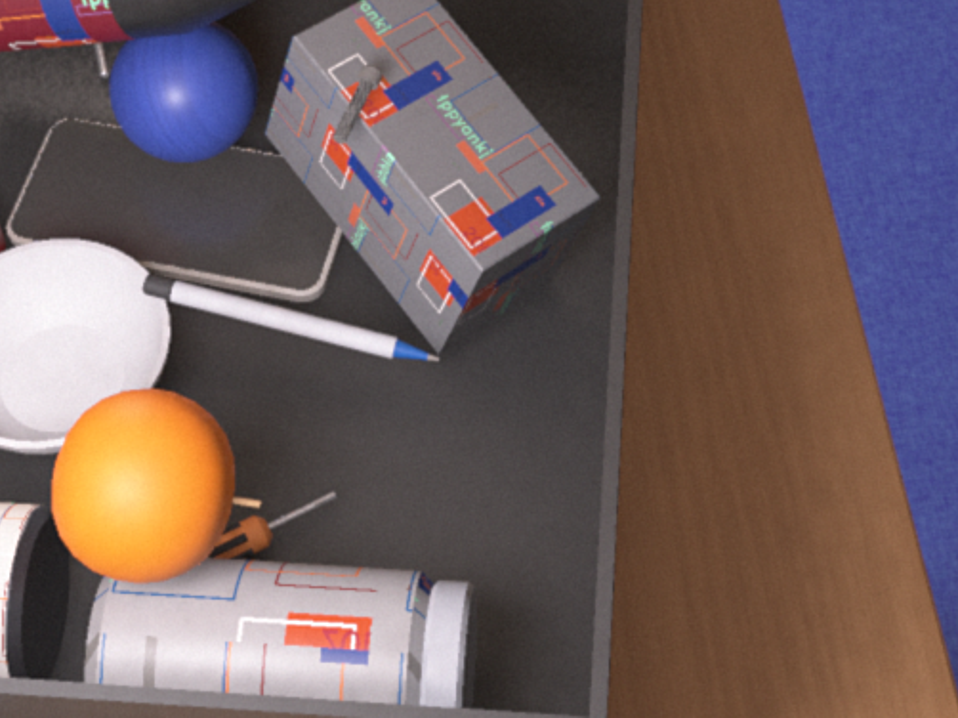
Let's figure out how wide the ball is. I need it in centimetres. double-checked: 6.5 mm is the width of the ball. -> 6.5 mm can't be right. It looks like about 6.5 centimetres.
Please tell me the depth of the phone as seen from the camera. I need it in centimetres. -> 94.3 centimetres
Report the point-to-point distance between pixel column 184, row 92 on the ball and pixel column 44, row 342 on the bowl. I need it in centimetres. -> 12.6 centimetres
